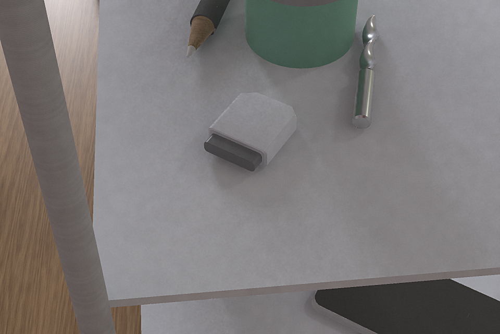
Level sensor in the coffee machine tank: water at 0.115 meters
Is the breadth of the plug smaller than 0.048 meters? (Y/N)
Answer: Y
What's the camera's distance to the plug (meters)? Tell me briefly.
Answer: 0.41 meters, roughly.
